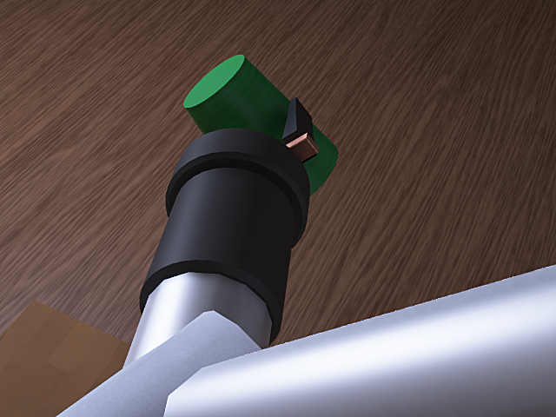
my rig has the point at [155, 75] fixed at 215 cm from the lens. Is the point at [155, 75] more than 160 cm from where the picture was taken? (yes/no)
yes
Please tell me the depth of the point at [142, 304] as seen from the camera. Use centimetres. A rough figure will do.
24 cm
